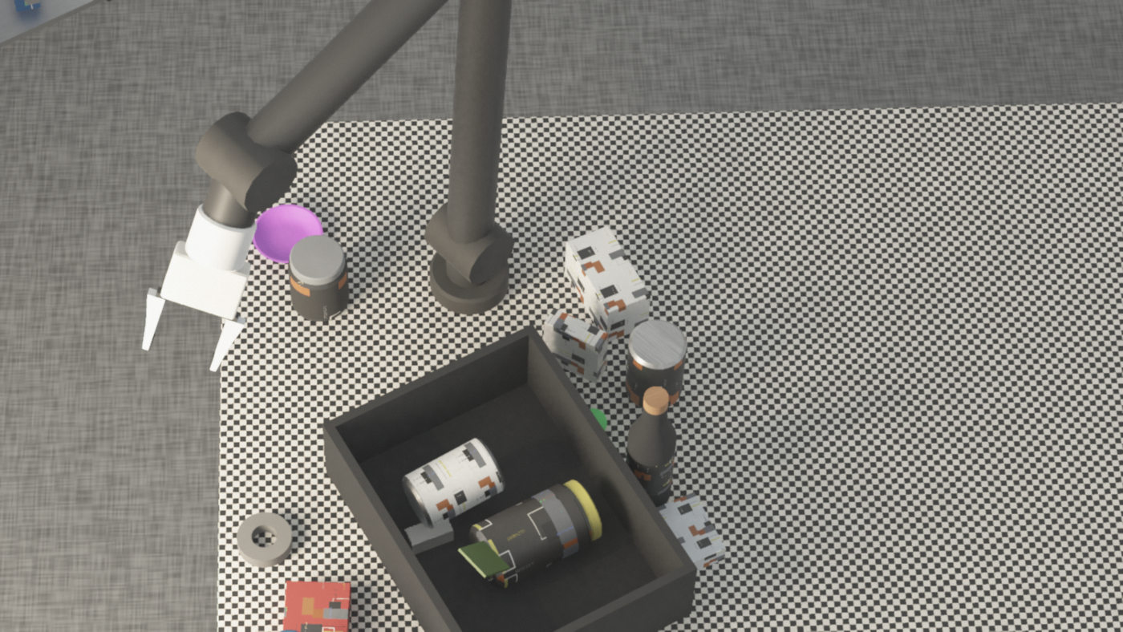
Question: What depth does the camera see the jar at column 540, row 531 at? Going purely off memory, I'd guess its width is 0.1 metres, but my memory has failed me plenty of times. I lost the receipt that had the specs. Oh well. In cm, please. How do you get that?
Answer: Physical size ≈ 8.6 cm
Edges: (520, 502), (552, 564)
Size in pixels = sqrt((552 - 520)^2 + (564 - 502)^2) = 70 px
Focal length ≈ 3020 px
Depth = focal length * physical size / size in pixels = 3020 * 8.6 / 70 = 371.0 cm
